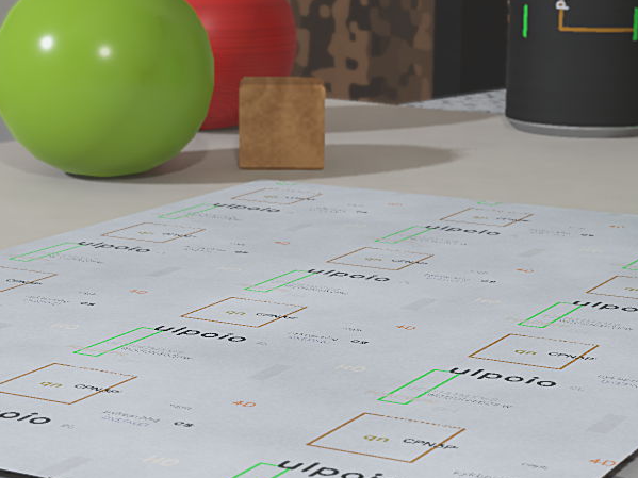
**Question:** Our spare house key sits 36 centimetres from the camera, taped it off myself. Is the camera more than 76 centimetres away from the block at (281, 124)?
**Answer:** No

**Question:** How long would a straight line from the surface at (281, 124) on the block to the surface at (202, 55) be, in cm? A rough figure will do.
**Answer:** 4 centimetres

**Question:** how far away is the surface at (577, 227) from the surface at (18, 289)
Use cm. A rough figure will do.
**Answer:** 18 centimetres

